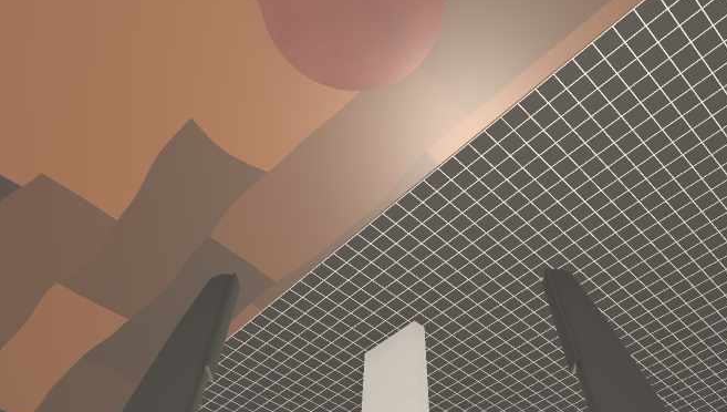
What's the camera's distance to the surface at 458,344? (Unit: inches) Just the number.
70.9

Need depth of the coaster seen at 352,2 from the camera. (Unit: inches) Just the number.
9.5

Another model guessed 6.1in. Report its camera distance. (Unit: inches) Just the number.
9.5

